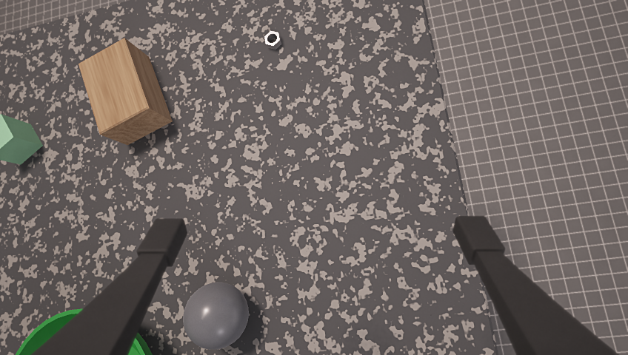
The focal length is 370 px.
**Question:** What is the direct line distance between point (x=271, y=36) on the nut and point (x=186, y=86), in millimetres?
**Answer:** Roughly 90 mm

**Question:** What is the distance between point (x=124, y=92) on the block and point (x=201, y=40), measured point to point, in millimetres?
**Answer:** Roughly 86 mm

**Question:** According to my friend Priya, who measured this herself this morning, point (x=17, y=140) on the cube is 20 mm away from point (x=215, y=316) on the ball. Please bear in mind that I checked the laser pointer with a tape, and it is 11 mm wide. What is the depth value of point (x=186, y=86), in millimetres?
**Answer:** Roughly 339 mm

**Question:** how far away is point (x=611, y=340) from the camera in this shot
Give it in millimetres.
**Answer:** Roughly 933 mm

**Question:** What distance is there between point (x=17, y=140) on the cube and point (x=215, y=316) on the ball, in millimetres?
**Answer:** About 255 mm, going by the photo. Is 20 mm a typo?

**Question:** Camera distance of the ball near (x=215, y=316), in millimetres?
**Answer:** Roughly 250 mm

